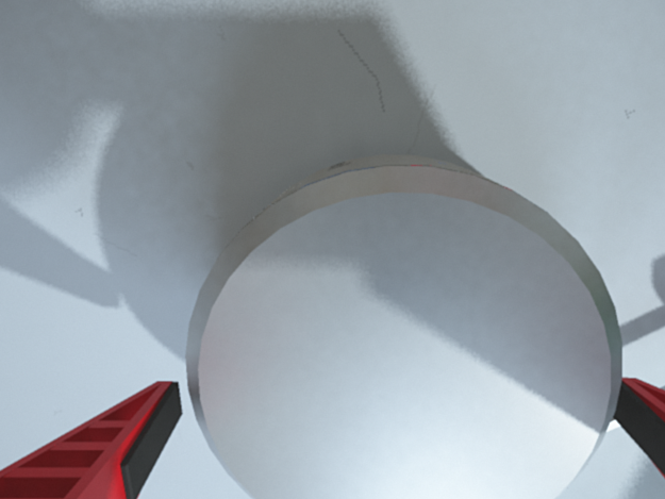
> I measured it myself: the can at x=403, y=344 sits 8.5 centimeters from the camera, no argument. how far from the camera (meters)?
That's given as 0.085 m.
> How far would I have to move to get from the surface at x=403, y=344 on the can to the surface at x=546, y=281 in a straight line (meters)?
It comes to 0.027 m.
